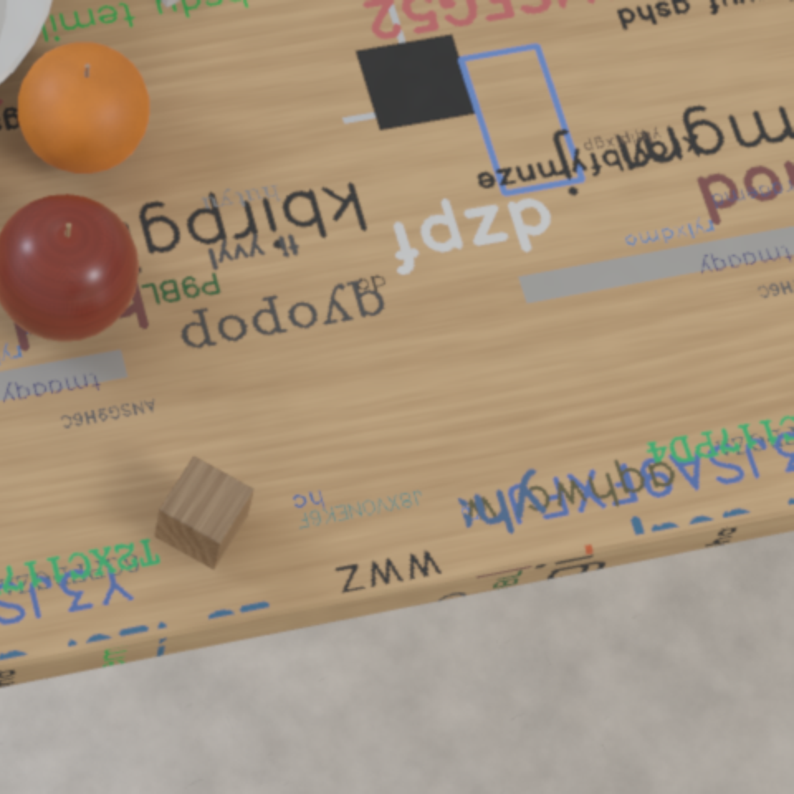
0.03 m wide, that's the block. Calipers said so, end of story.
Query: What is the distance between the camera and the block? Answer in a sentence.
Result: That's 1.21 m.
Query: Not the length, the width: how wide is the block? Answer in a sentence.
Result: I'll go with the given 0.03 m.
